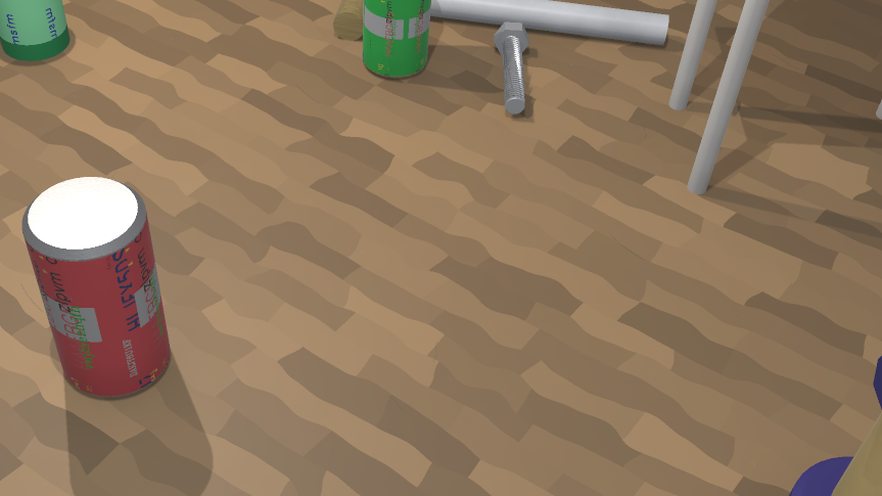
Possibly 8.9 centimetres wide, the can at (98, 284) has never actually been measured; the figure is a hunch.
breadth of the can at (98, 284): 6.4 centimetres
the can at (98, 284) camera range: 57.4 centimetres
